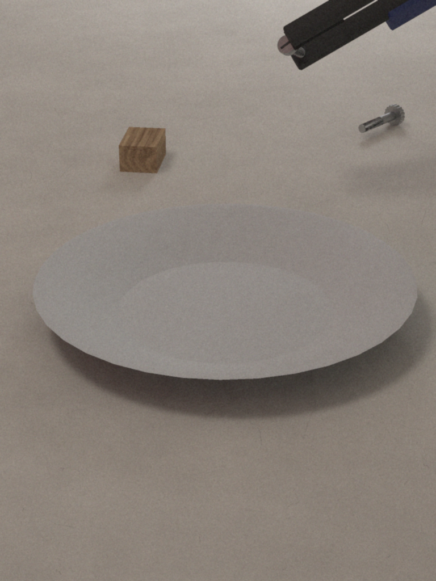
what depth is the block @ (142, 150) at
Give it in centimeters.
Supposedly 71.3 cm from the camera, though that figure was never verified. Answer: About 84.1 cm
